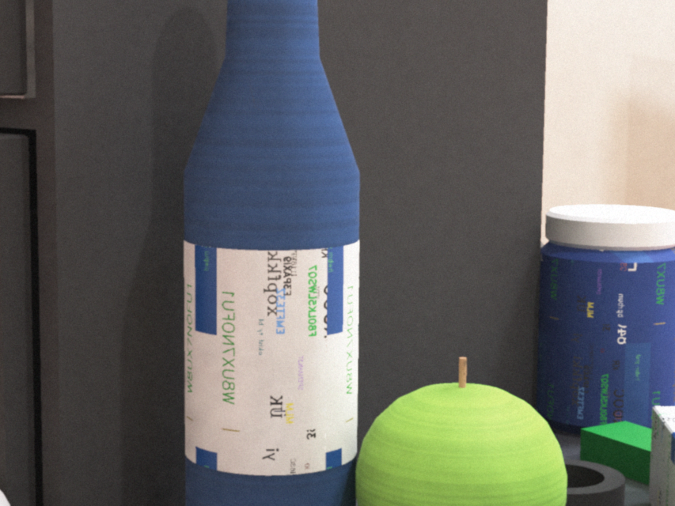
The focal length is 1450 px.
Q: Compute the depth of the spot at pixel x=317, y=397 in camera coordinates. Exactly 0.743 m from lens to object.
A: 0.743 m
